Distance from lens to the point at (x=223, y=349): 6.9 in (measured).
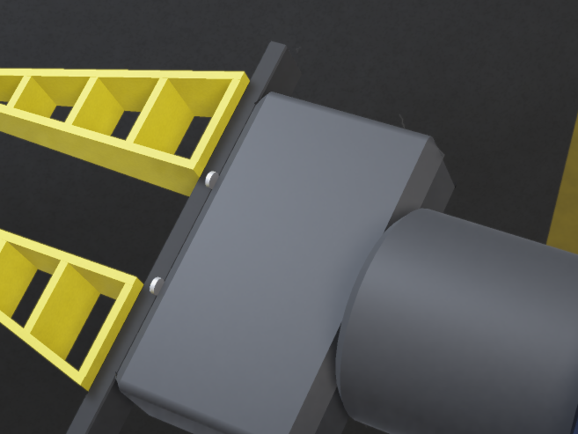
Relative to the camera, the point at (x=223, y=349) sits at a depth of 6.9 in.
